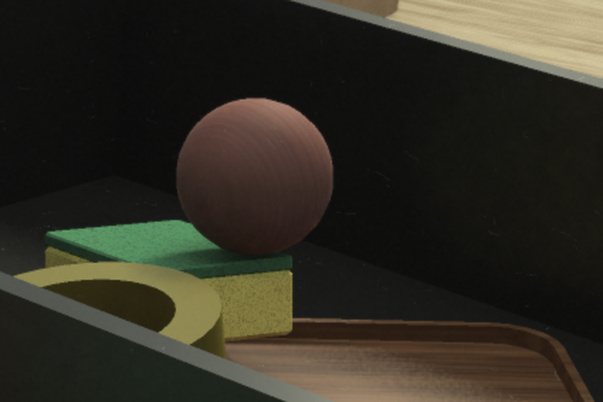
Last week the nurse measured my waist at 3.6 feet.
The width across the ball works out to 0.2 feet.
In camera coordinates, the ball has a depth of 4.3 feet.
